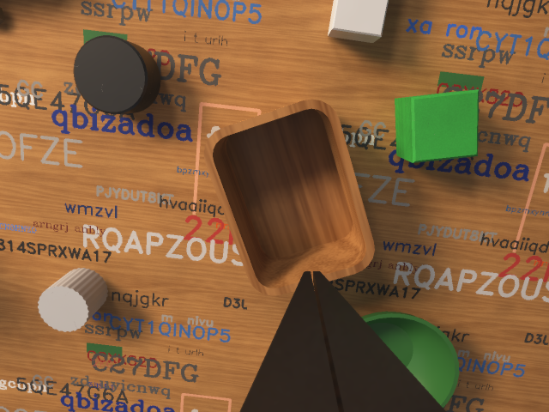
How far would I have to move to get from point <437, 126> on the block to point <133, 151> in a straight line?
20.3 centimeters
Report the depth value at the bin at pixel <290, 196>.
27.9 centimeters
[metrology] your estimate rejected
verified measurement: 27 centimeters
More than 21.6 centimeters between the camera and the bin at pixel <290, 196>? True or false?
True
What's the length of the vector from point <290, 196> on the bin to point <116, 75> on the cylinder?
13.2 centimeters
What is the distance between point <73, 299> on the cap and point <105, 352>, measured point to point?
6.9 centimeters
